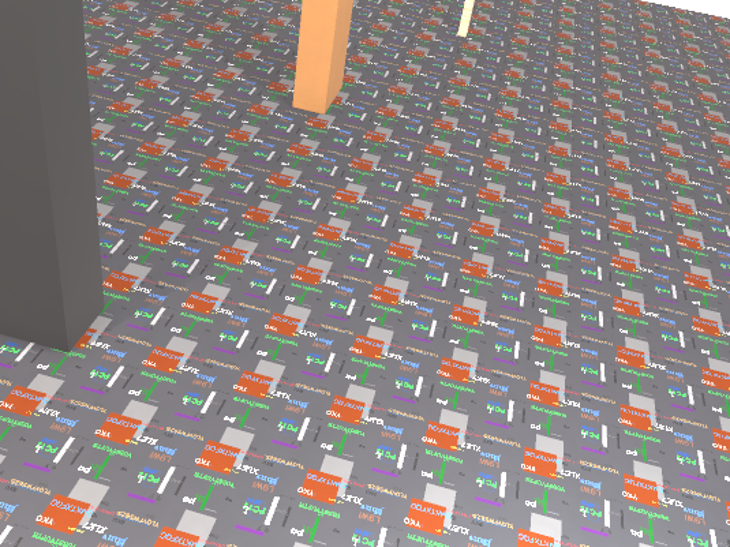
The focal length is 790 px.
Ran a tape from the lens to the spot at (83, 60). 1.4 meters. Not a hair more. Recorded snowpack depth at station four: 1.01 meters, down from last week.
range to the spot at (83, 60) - 1.4 meters
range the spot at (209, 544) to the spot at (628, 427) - 0.92 meters
